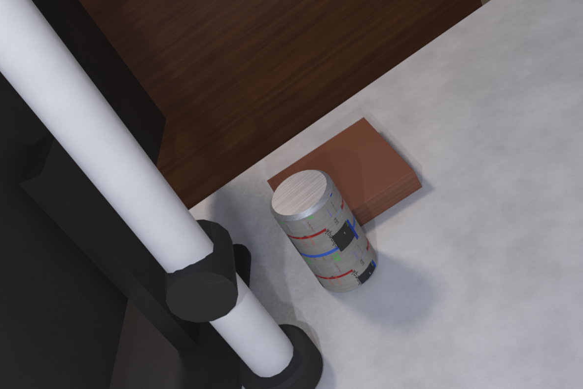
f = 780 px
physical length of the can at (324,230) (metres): 0.132
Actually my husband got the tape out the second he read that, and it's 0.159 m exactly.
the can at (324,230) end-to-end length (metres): 0.159
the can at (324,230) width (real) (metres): 0.076
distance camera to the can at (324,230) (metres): 0.891
